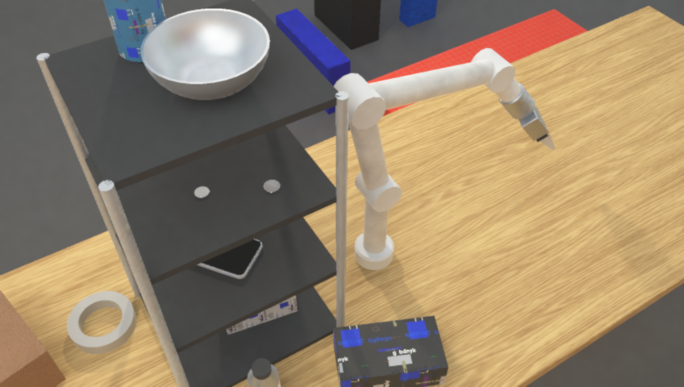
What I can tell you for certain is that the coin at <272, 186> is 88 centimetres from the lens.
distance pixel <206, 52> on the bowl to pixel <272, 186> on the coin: 19.8 centimetres
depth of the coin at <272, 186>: 88 centimetres
